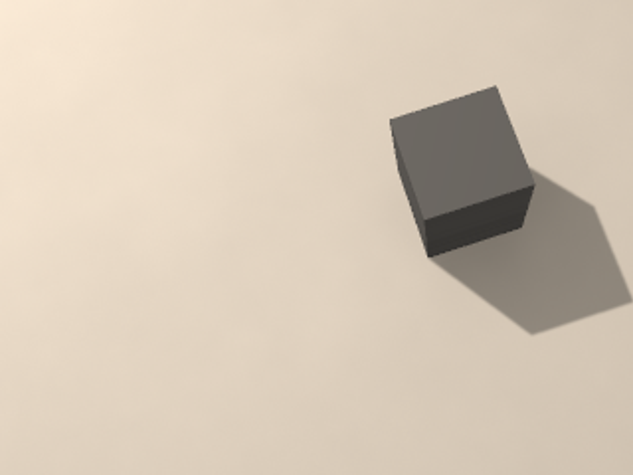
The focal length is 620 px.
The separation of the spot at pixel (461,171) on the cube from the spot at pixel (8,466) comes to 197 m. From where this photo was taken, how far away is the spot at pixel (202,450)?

229 mm.

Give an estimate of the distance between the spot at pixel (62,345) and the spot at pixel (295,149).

119 mm.

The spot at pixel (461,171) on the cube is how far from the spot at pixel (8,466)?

197 m can't be right. It looks like about 197 mm.

